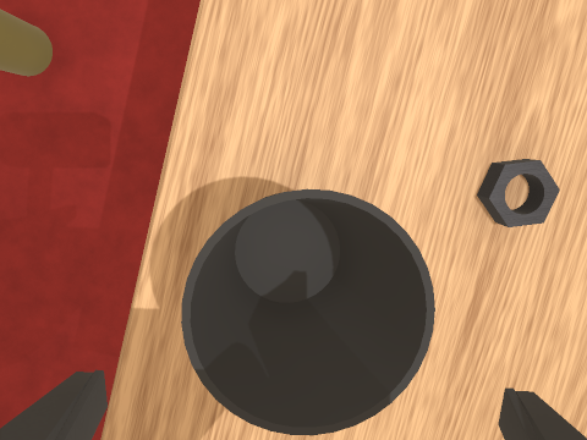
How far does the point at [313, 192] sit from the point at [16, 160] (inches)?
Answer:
41.2 inches
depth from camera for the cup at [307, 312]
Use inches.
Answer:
11.9 inches
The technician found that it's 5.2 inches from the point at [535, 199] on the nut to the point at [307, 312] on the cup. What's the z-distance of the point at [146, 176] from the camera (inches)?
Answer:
44.6 inches
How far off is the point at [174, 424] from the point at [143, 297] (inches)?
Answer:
2.8 inches
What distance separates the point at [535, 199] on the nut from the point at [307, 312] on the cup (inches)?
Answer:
5.2 inches
